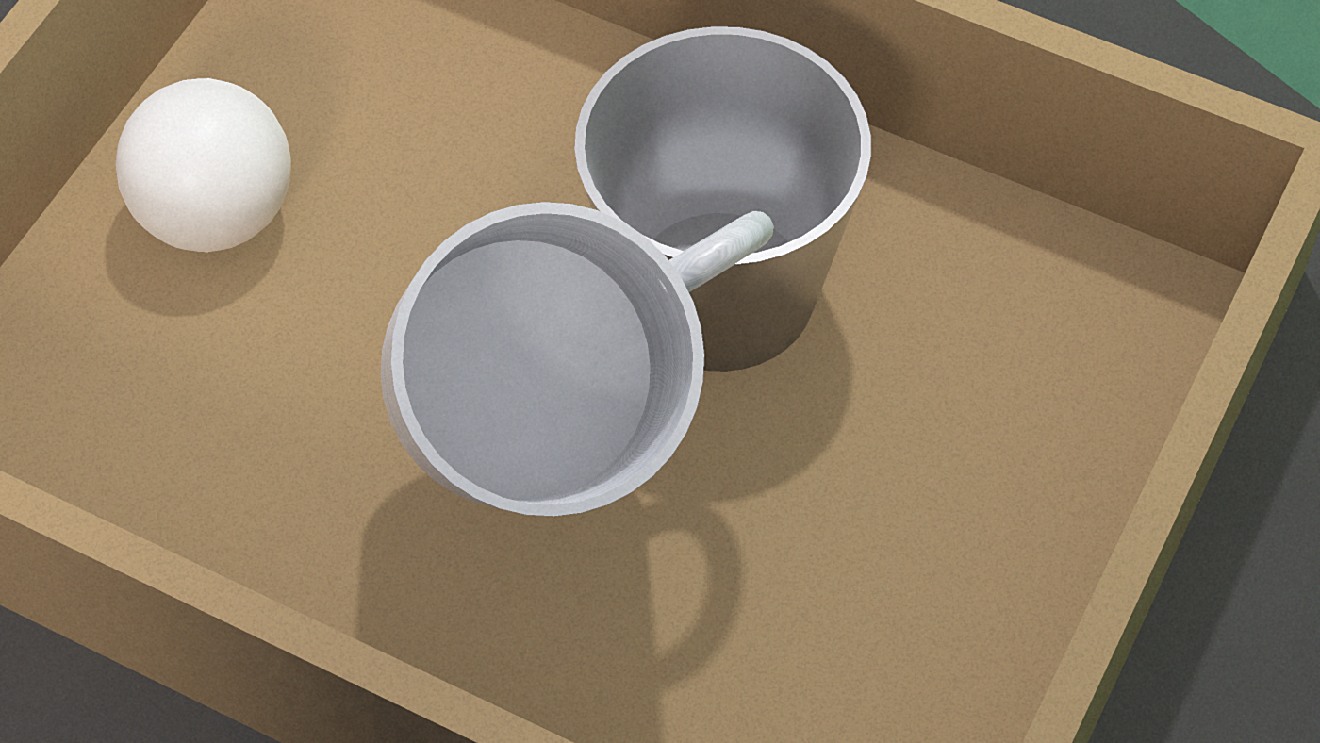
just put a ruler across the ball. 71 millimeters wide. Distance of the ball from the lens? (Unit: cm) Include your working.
Actual size ≈ 7.1 cm, as given
Opposite edges: (141, 103), (265, 226)
Apparent size = √((265 − 141)² + (226 − 103)²) = 175 px
Focal length ≈ 2600 px
Distance from the camera = focal length × actual size ÷ apparent size = 2600 × 7.1 ÷ 175 = 105.5 cm
